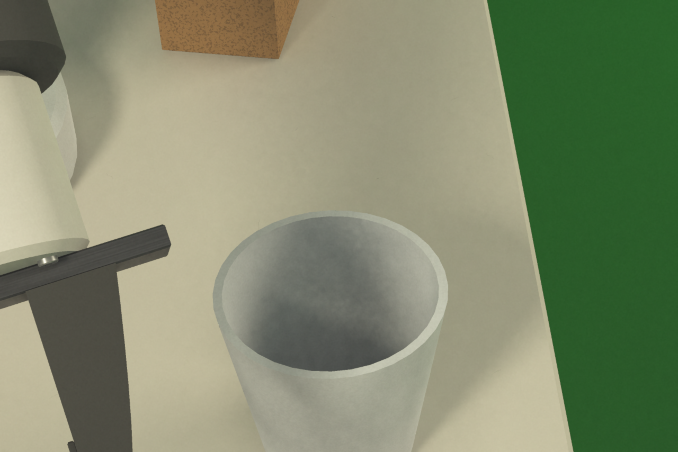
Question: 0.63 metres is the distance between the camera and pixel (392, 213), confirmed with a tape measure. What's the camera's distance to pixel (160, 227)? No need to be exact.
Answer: approximately 0.38 metres

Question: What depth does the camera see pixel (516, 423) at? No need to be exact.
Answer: approximately 0.55 metres

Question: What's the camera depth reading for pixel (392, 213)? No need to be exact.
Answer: 0.63 metres

